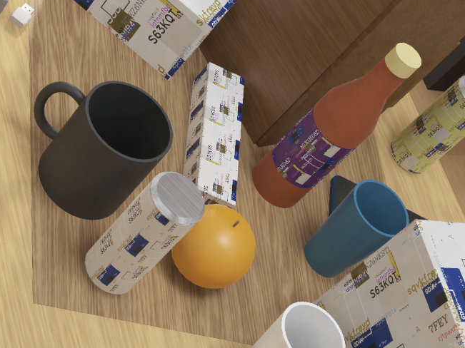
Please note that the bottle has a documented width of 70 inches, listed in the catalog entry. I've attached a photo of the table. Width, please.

It looks closer to 2.3 inches, so I'd double-check that 70 inches.

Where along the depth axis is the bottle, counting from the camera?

47.1 inches.

